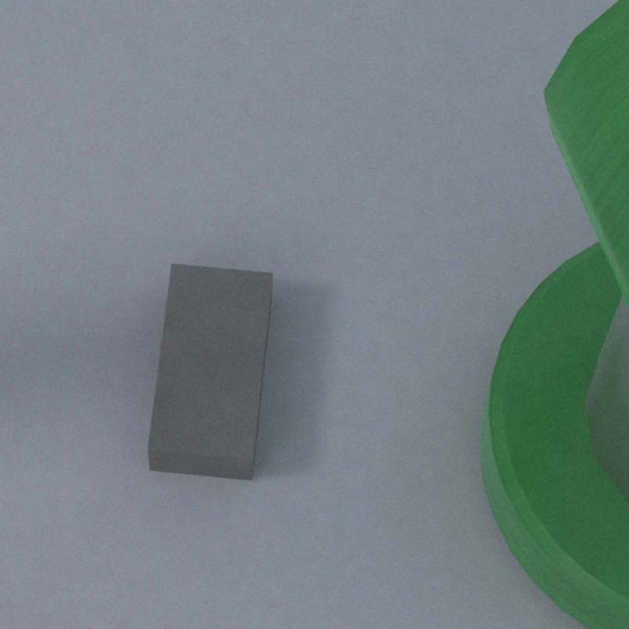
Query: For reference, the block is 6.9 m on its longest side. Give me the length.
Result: 6.9 m can't be right. It looks like about 6.9cm.
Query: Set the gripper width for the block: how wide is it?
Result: 3.4cm.
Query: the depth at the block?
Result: 67cm.
